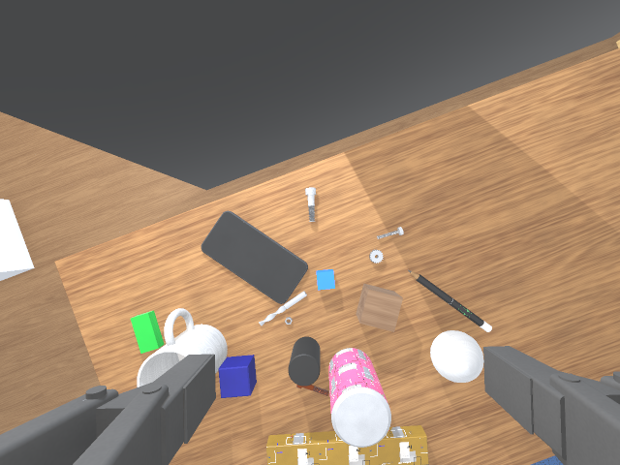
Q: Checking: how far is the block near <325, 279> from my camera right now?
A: 424mm
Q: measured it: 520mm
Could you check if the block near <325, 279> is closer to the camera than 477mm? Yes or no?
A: no
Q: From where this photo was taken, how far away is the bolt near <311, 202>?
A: 536mm
